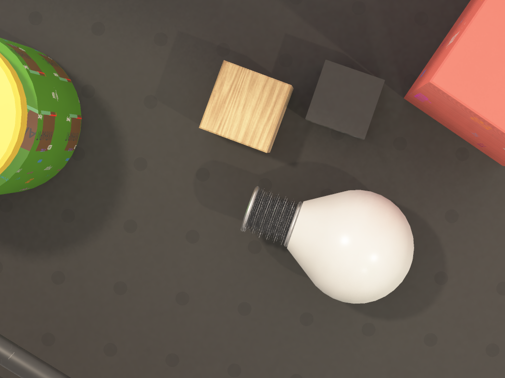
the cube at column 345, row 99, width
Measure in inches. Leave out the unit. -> 1.3
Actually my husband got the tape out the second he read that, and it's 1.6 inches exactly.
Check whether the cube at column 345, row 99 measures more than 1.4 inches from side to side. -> yes
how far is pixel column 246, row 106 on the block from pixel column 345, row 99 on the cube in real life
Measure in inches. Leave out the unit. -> 2.5
